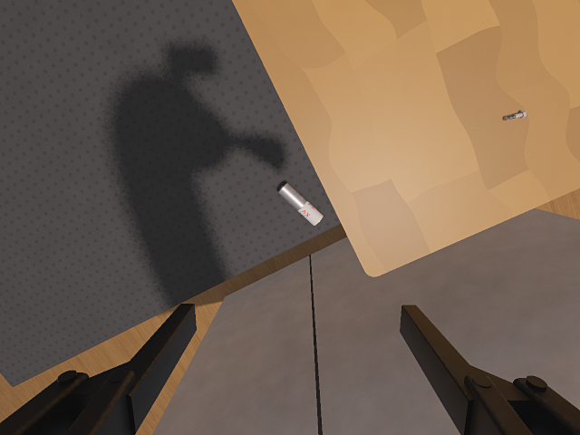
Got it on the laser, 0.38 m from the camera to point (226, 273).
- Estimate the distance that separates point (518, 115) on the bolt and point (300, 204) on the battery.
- Approximately 0.252 m.
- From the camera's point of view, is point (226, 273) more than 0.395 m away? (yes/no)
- No.
